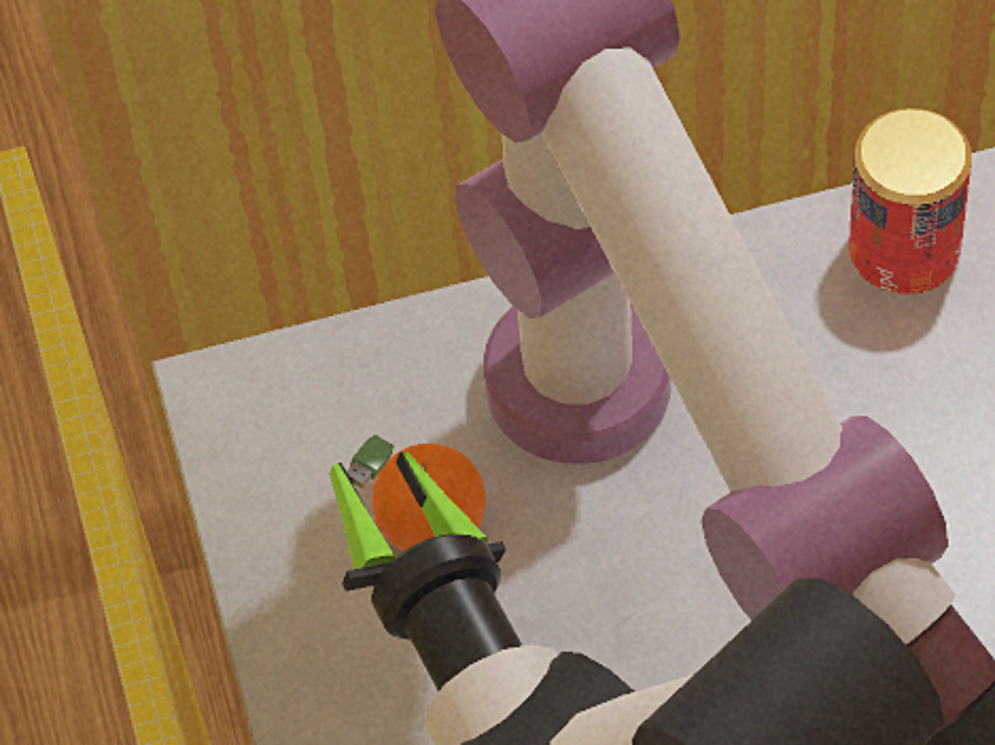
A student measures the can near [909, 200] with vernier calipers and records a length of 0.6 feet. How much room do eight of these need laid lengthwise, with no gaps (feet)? 4.8 feet
